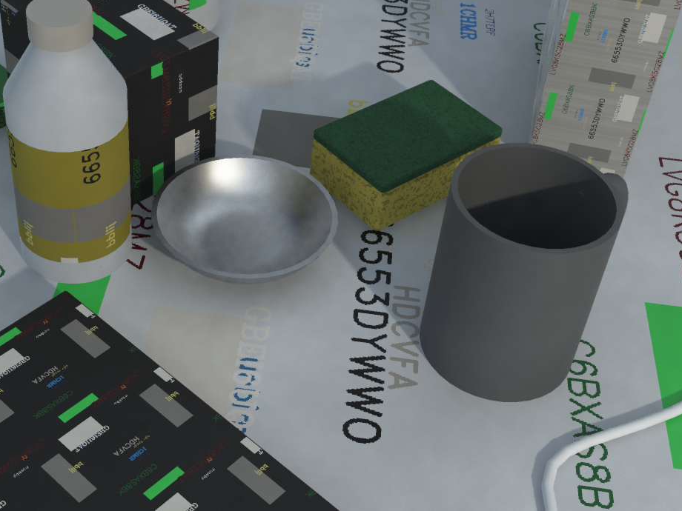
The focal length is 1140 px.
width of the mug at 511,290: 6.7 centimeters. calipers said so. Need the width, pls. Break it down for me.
True size: about 6.7 cm (your figure)
No estimate is needed, so the answer is 6.7 cm.
